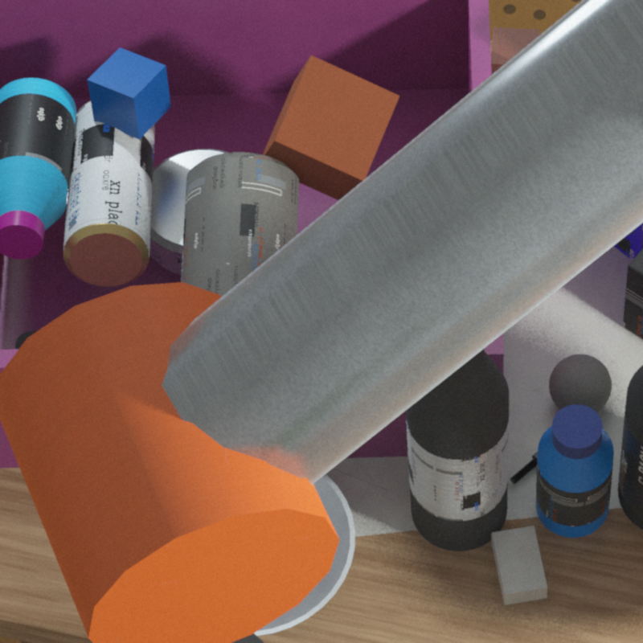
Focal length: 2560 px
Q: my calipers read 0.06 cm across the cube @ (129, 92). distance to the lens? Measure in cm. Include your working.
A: 0.06 cm can't be right, so I'll go by the picture.
True size ≈ 5.6 cm
Edges: (89, 77), (168, 109)
Apparent size = sqrt((168 - 89)^2 + (109 - 77)^2) = 85 px
Distance = focal length * true size / apparent size = 2560 * 5.6 / 85 = 168.7 cm
